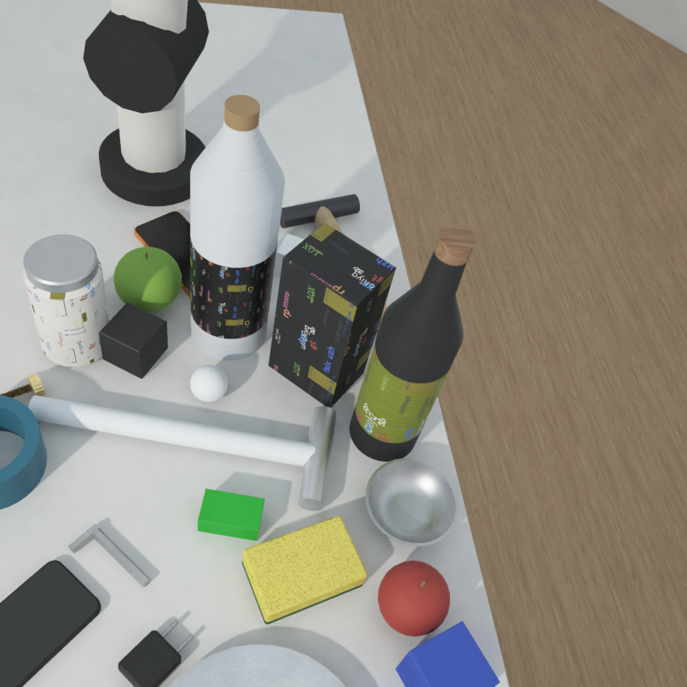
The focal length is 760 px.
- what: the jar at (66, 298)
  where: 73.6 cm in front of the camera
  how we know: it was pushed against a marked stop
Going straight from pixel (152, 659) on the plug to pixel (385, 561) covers 23.5 cm.
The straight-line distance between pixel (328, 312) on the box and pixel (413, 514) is 22.8 cm.
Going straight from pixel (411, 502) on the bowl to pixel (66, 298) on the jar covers 40.3 cm.
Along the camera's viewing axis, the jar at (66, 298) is 73.6 cm out.
